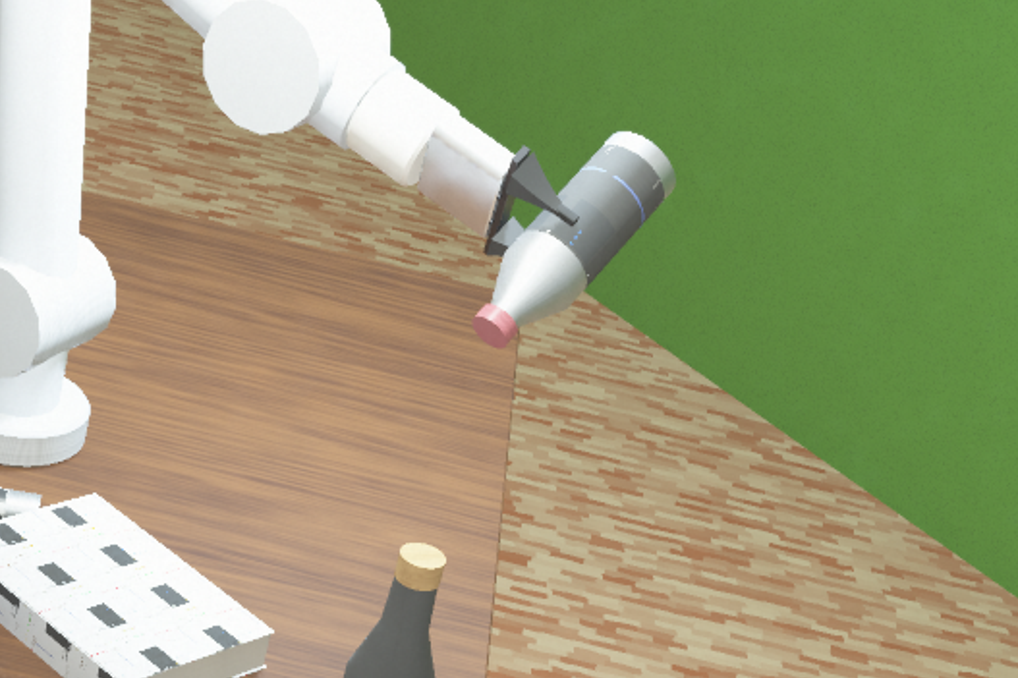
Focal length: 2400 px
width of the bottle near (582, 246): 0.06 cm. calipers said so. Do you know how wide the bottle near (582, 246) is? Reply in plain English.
It looks closer to 0.06 m, so I'd double-check that 0.06 cm.
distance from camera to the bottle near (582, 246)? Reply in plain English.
Around 1.68 m.
